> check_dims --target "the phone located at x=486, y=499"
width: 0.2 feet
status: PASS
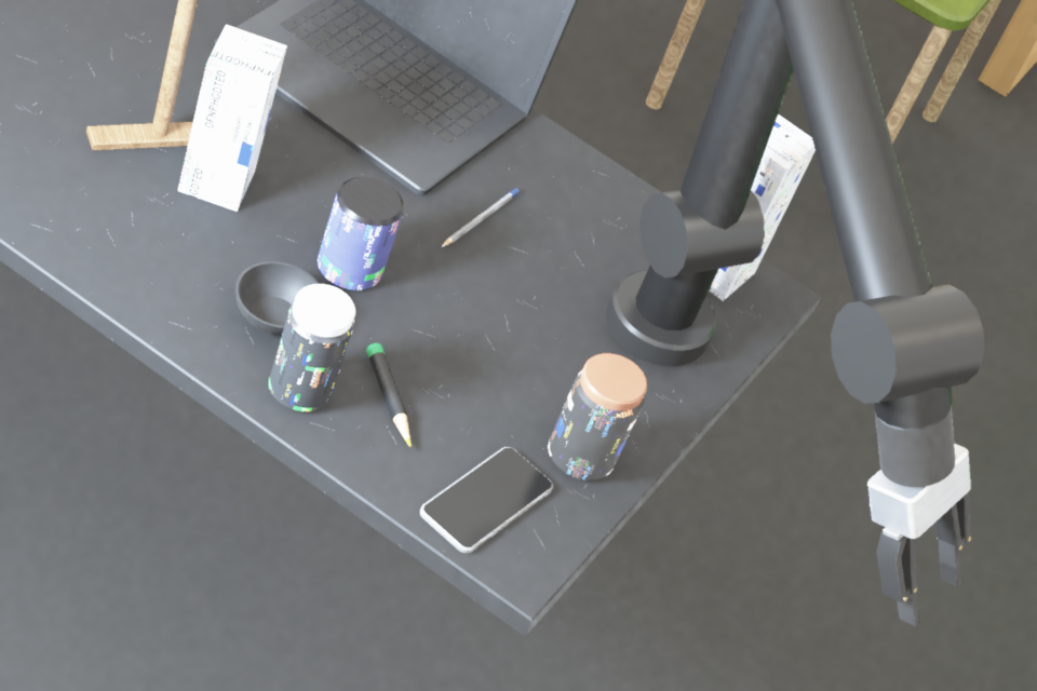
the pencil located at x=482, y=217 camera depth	7.5 feet
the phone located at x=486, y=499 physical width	0.2 feet
